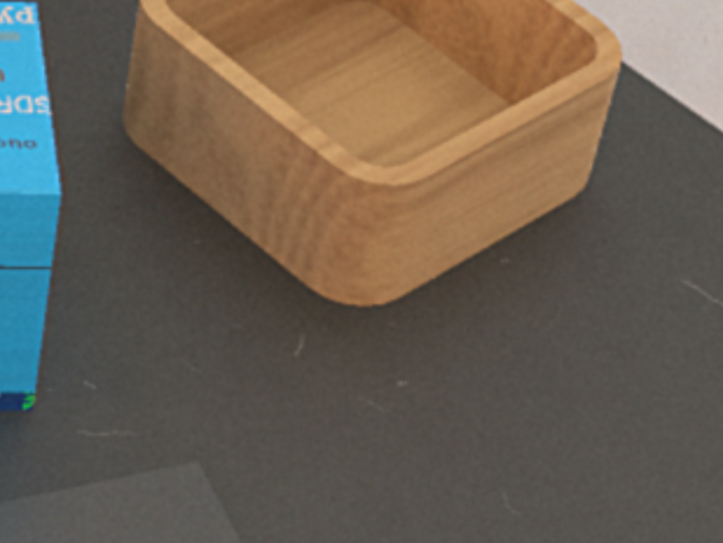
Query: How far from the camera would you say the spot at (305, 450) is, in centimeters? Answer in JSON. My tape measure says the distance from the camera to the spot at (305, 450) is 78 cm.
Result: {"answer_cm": 78}
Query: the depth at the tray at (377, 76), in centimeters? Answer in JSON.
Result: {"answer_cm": 88.2}
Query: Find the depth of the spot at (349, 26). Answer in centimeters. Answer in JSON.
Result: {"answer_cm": 89.6}
